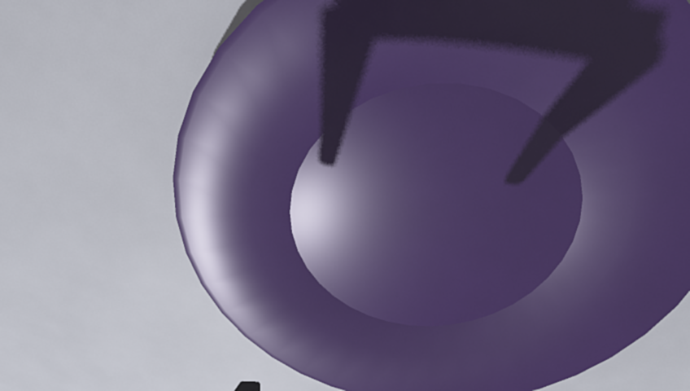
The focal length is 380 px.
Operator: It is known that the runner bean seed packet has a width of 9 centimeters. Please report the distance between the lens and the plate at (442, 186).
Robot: 17 centimeters.
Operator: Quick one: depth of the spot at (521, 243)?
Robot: 18 centimeters.
